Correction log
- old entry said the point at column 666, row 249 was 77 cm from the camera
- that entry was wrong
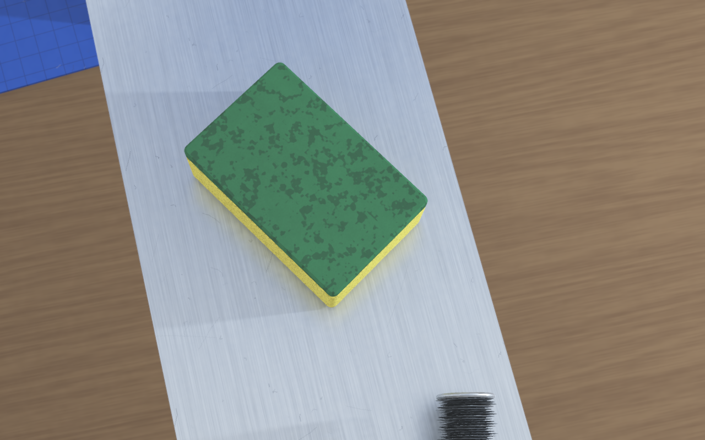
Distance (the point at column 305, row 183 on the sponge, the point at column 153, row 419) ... 31 cm.
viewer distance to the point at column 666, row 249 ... 74 cm.
